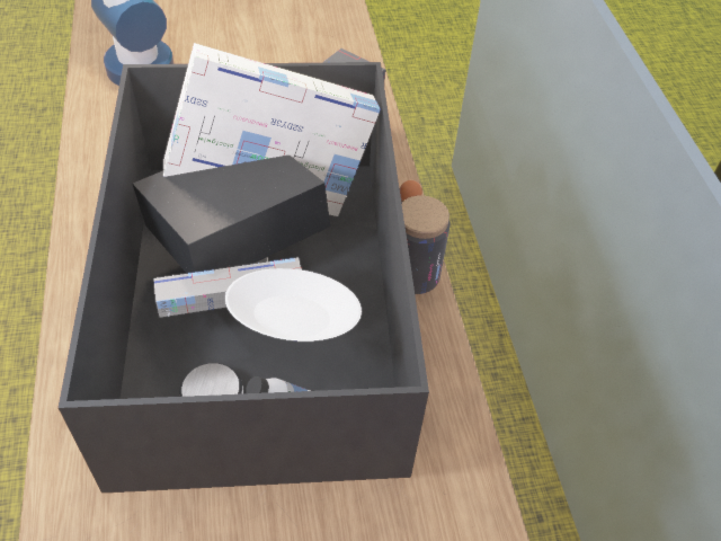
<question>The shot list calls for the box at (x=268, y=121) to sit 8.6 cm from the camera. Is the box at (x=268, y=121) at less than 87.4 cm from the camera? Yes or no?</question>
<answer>No</answer>
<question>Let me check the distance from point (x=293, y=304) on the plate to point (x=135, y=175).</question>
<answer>39.8 cm</answer>
